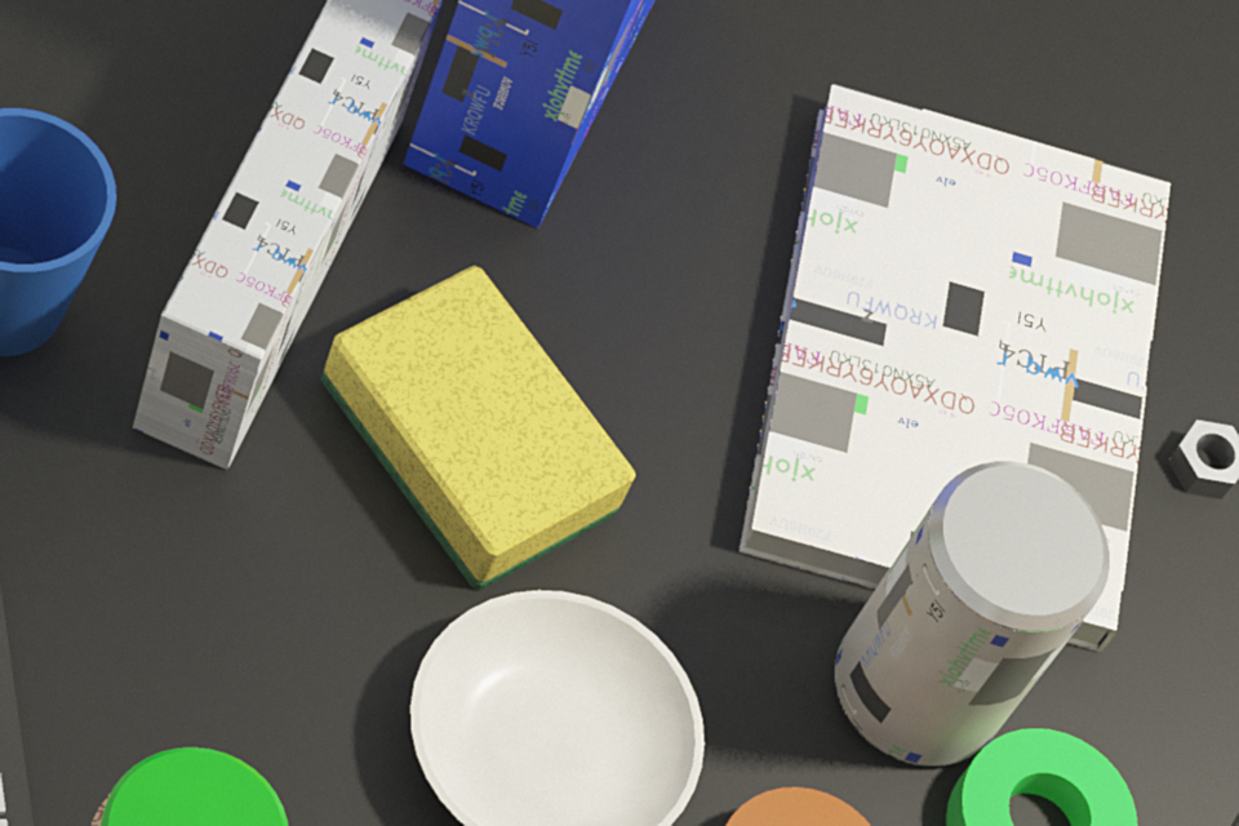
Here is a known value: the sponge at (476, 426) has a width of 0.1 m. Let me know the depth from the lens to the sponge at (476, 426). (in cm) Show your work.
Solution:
Physical span ≈ 10.0 cm (given)
Edge pixels: (396, 483), (554, 367)
Apparent span = sqrt((554 - 396)^2 + (483 - 367)^2) = 196 px
Focal length ≈ 3690 px
Depth = focal length * physical span / apparent span = 3690 * 10.0 / 196 = 188.3 cm
